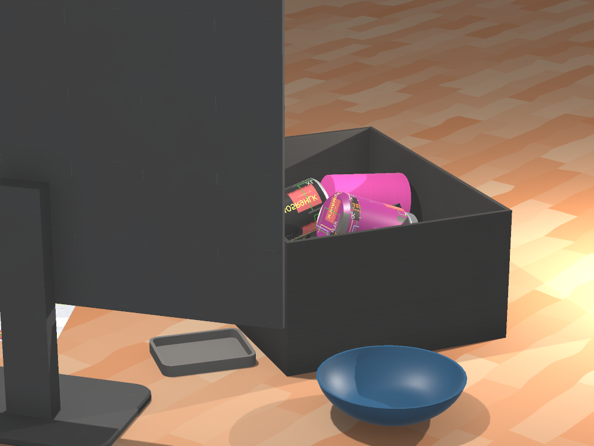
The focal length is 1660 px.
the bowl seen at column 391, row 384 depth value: 1.94 m.
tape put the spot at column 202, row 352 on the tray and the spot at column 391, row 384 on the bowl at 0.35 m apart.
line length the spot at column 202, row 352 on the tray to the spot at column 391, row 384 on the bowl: 0.35 m.
